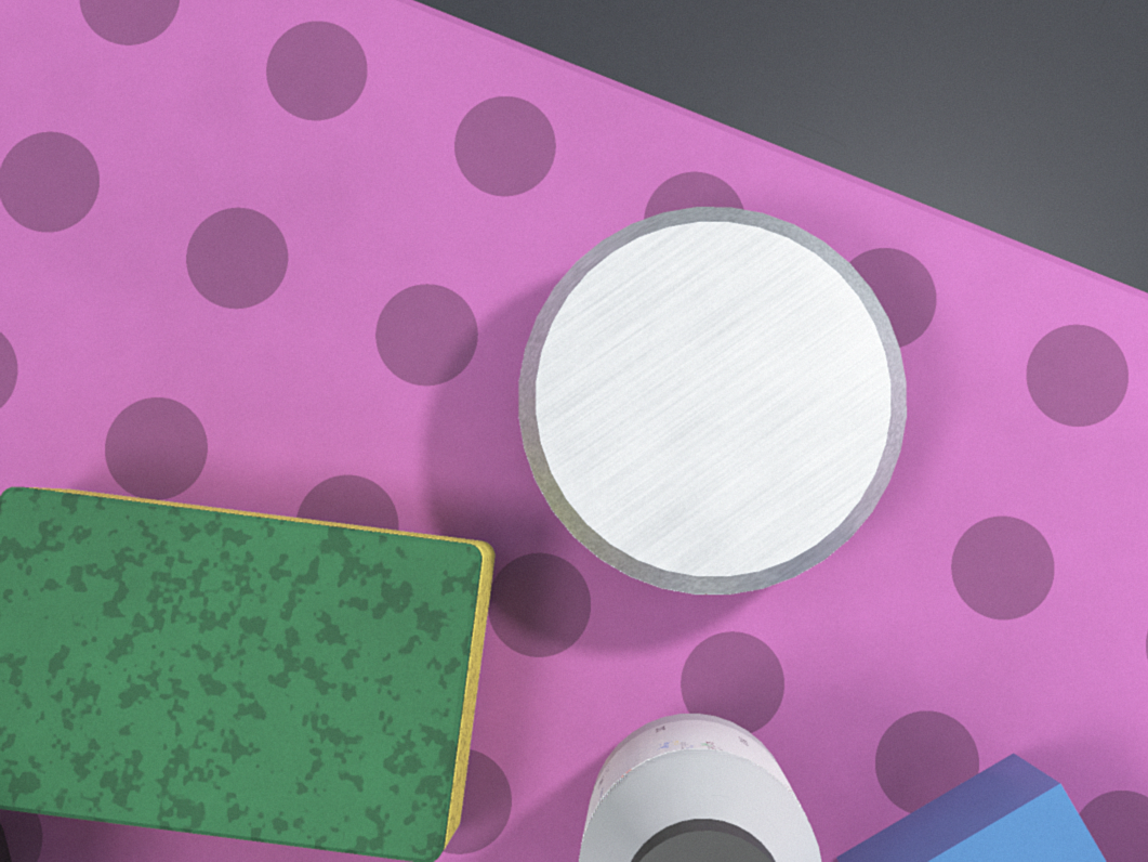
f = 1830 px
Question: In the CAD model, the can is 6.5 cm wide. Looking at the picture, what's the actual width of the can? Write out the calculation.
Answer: Real span ≈ 6.5 cm (as stated)
There's nothing to calculate: the width is 6.5 cm.
